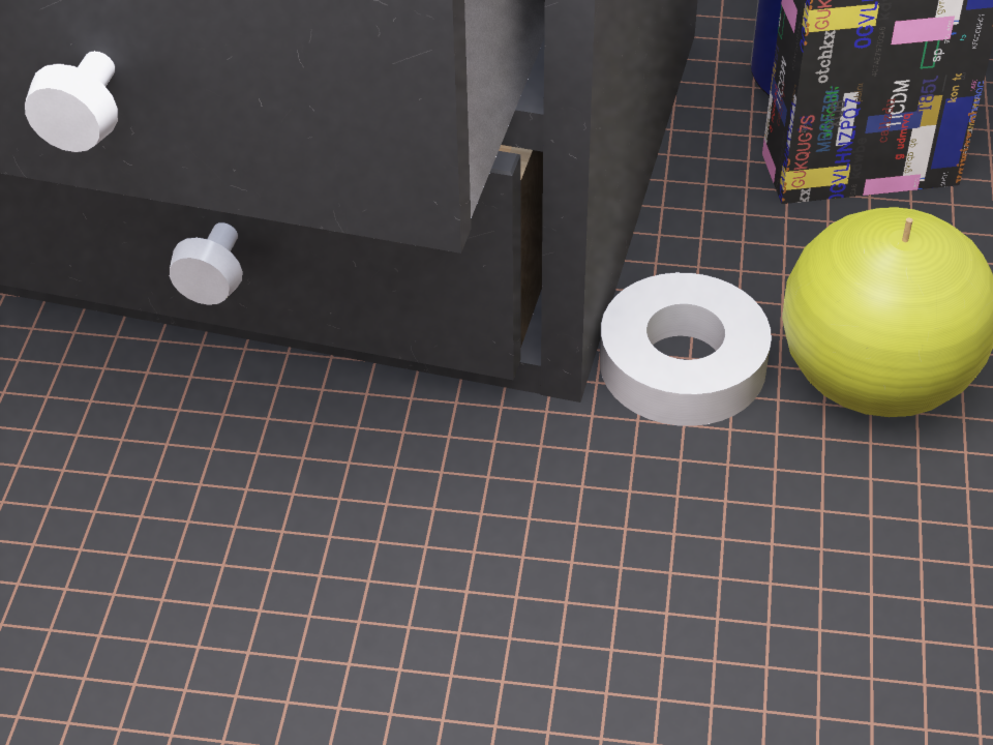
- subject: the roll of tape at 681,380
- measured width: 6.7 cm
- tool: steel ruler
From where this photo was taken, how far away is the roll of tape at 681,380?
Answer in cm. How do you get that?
Real size: about 6.7 cm (as stated)
Edge pixels: (601, 337), (766, 361)
Size in the image = sqrt((766 - 601)^2 + (361 - 337)^2) = 167 px
Focal length: about 1770 px
Distance = focal length * real size / size in the image = 1770 * 6.7 / 167 = 71.0 cm
